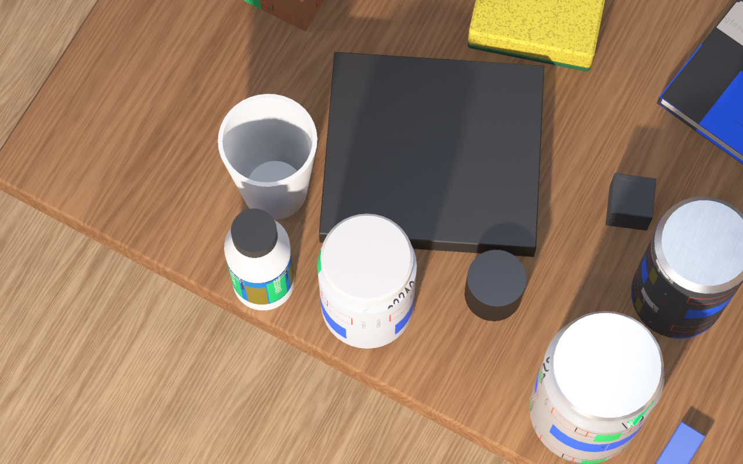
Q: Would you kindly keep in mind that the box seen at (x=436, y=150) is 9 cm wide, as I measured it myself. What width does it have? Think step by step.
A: Real span ≈ 9.0 cm (given)
Answer: 9.0 cm
